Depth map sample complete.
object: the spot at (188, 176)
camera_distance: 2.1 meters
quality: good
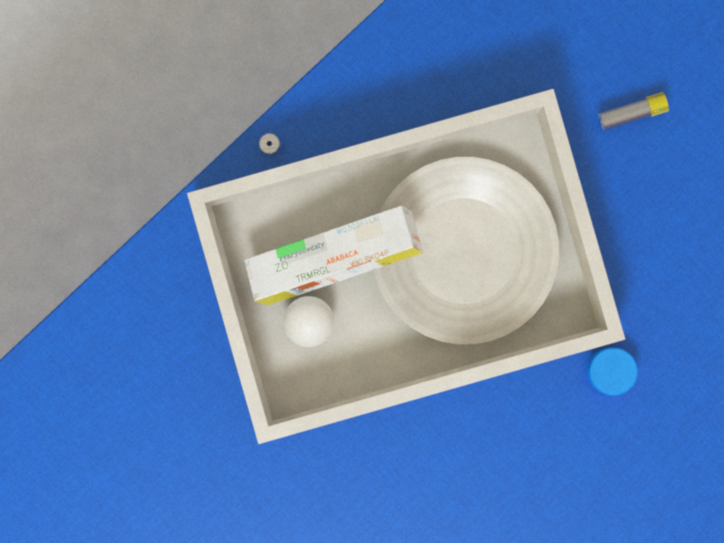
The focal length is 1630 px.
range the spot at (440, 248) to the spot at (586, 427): 0.2 meters
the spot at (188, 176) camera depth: 2.1 meters
